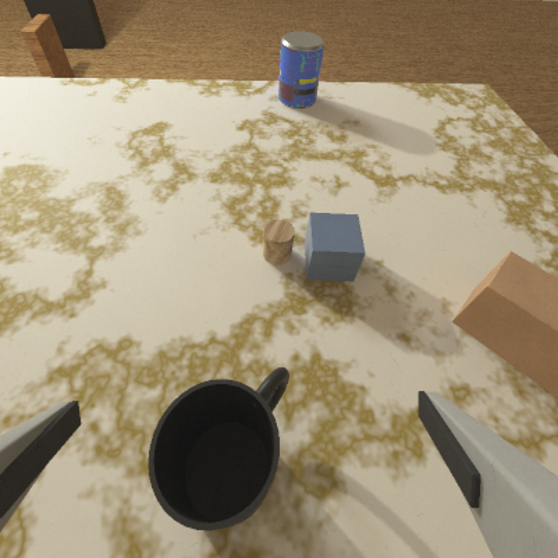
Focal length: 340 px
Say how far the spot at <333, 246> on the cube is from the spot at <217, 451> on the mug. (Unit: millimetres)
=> As the crow flies, the spot at <333, 246> on the cube to the spot at <217, 451> on the mug is 216 millimetres.
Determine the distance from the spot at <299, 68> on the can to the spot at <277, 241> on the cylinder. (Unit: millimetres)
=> The 3D distance between the spot at <299, 68> on the can and the spot at <277, 241> on the cylinder comes to 357 millimetres.
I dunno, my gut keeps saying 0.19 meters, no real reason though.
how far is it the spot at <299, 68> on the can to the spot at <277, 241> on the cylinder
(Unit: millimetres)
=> Taking depth into account, the spot at <299, 68> on the can and the spot at <277, 241> on the cylinder are 357 millimetres apart.
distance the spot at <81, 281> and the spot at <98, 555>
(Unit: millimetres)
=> The spot at <81, 281> and the spot at <98, 555> are 245 millimetres apart.
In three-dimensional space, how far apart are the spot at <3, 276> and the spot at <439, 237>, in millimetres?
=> The Euclidean distance from the spot at <3, 276> to the spot at <439, 237> measures 531 millimetres.
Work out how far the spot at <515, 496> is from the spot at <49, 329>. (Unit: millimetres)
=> Between the spot at <515, 496> and the spot at <49, 329>, the distance is 403 millimetres.
